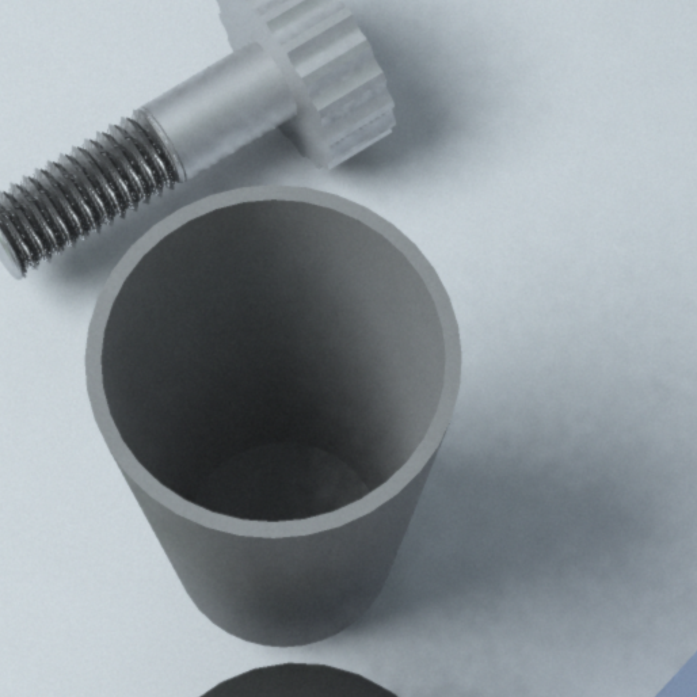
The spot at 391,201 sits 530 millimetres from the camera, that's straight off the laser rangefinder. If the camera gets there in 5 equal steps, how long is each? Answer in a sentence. That would be 106 millimetres.
